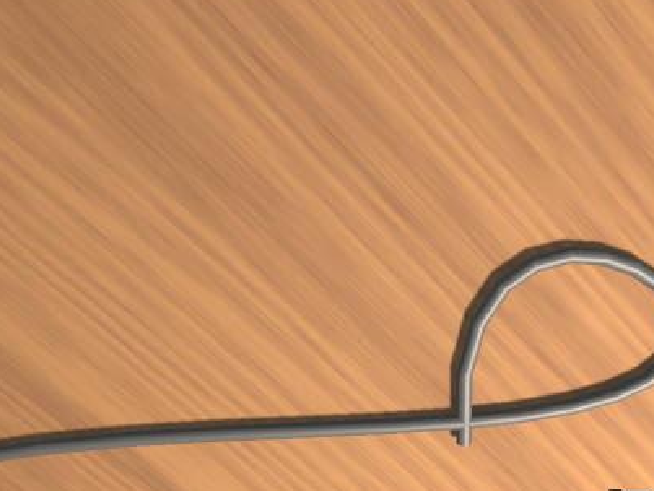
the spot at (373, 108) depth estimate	264 millimeters
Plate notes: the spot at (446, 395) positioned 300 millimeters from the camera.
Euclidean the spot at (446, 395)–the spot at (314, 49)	149 millimeters
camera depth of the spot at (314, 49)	253 millimeters
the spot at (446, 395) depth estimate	300 millimeters
